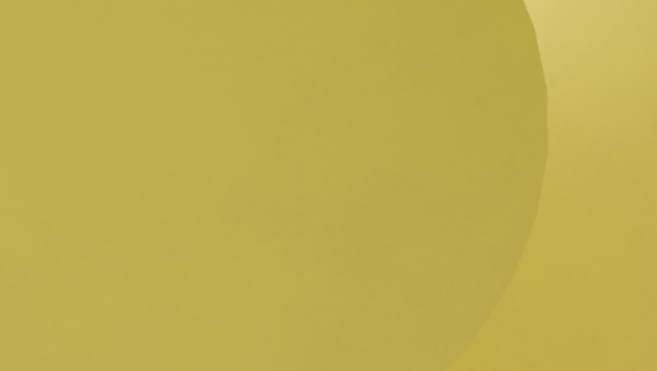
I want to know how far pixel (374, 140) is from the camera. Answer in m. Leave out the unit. 0.875
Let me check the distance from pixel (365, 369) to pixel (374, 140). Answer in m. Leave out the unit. 0.038
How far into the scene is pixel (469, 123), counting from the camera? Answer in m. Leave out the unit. 0.877
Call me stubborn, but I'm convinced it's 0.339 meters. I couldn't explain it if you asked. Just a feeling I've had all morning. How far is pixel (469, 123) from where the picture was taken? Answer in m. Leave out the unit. 0.877
